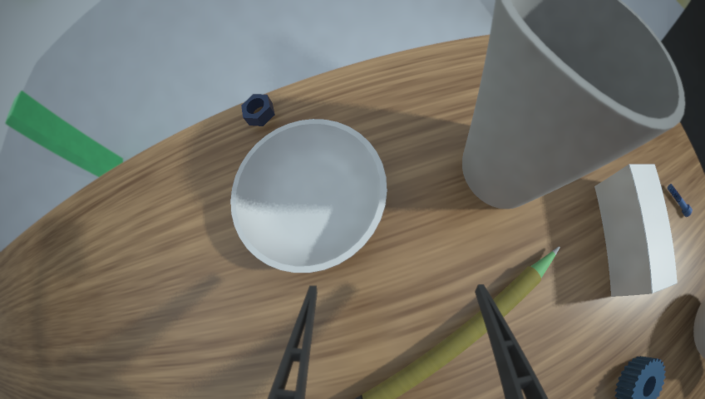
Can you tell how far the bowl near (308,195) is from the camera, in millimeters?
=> 159
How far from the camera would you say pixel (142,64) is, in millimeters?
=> 1504
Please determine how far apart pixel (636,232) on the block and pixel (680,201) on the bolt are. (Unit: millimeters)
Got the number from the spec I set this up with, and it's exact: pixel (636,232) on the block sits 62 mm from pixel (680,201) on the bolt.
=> 62
